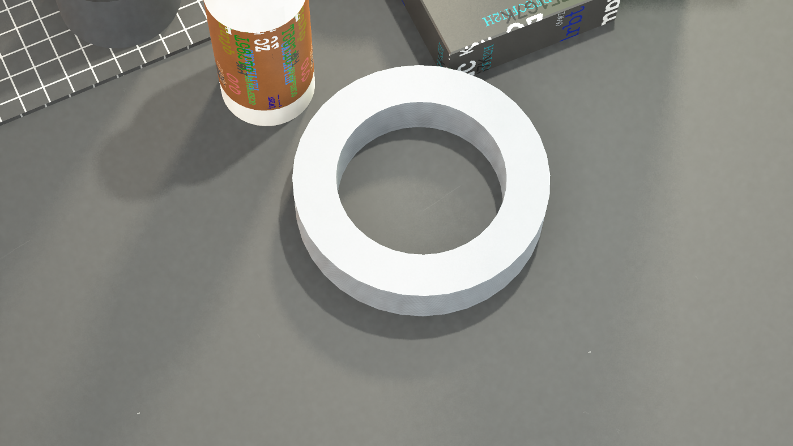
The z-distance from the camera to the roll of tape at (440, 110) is 0.676 m.
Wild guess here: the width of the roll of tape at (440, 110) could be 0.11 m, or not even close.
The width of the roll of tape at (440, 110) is 0.114 m.
